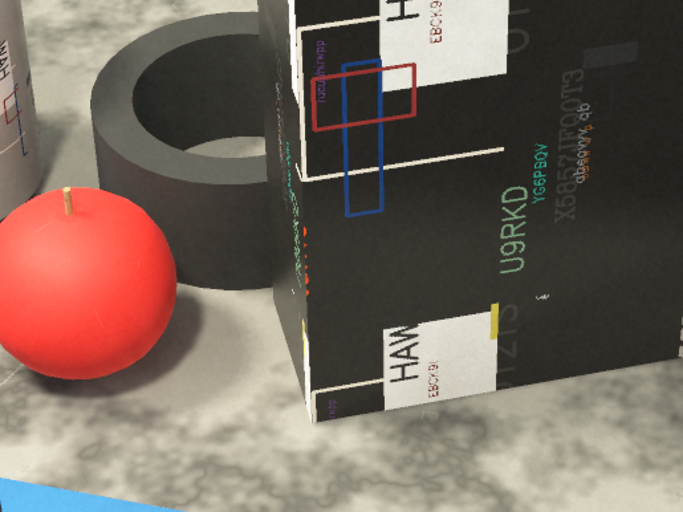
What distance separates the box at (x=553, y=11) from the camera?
The box at (x=553, y=11) is at a depth of 63.9 centimetres.
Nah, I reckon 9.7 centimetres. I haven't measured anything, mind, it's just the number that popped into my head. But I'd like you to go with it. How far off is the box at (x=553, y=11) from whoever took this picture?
The distance between the lens and the box at (x=553, y=11) is 63.9 centimetres.
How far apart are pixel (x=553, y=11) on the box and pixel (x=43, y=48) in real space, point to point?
The distance from pixel (x=553, y=11) on the box to pixel (x=43, y=48) is 31.6 centimetres.
